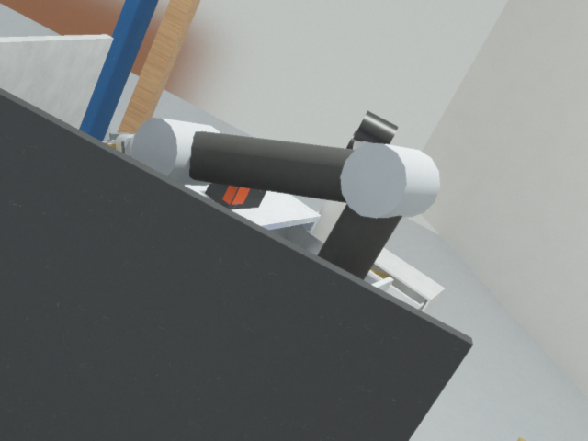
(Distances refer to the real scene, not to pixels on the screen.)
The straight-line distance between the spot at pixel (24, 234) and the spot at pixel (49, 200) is 2.4 inches.
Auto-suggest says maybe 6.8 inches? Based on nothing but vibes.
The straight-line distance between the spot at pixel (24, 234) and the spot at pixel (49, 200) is 2.4 inches.
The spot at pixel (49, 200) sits 33.2 inches from the camera.
